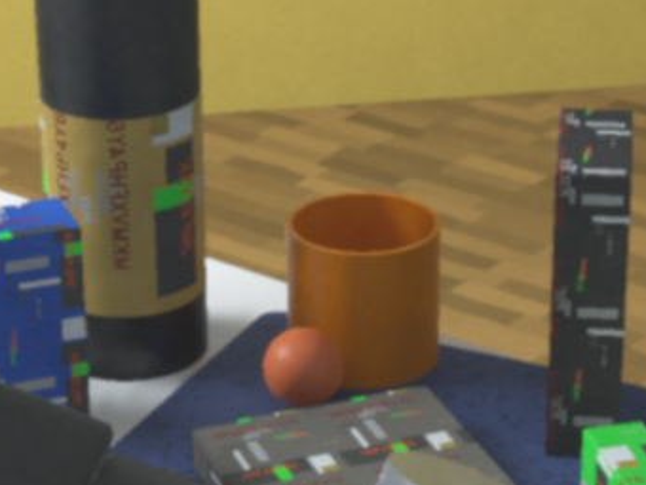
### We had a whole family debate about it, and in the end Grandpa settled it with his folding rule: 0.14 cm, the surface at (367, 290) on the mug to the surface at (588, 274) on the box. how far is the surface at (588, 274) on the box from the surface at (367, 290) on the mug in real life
I think there's been a mix-up: it looks like 0.14 metres, not 0.14 cm.

